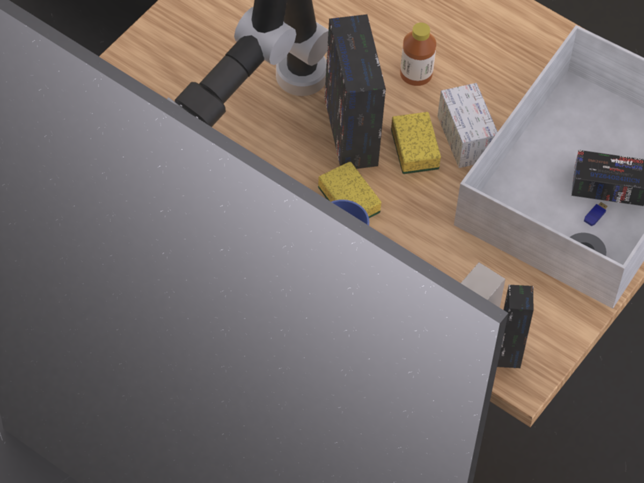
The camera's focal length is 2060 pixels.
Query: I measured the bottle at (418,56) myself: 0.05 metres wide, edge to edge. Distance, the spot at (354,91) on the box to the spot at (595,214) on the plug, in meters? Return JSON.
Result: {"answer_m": 0.41}
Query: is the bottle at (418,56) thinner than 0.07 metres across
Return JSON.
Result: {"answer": true}
